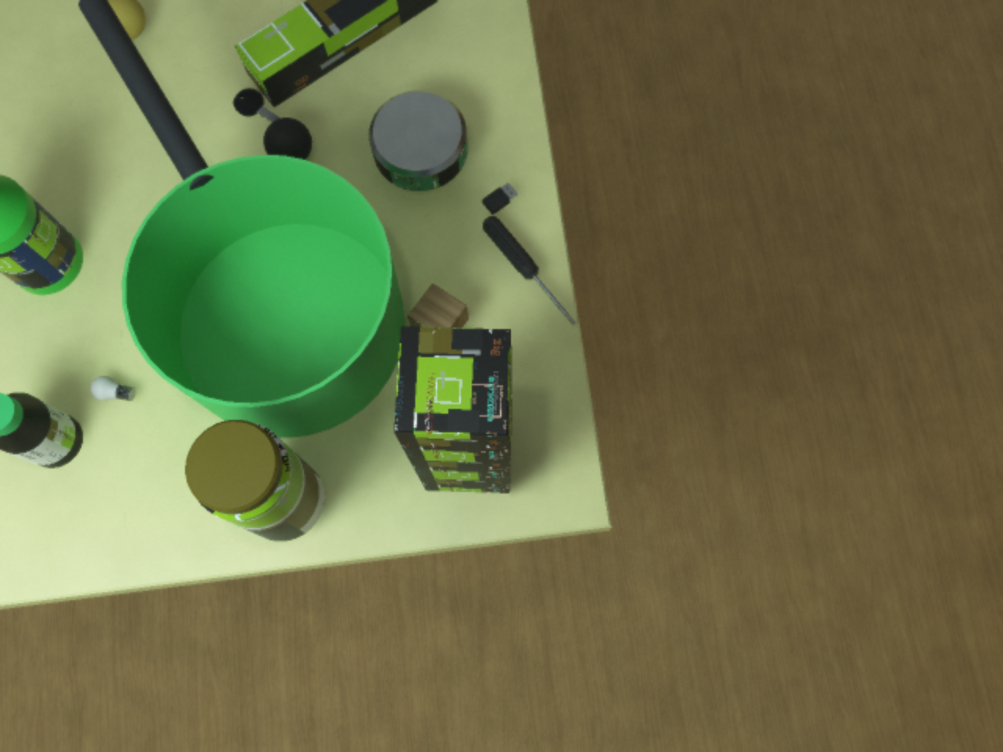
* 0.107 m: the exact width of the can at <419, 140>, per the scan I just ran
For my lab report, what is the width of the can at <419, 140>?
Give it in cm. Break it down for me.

Actual span = 10.7 cm (given)
No estimate is needed, so the answer is 10.7 cm.
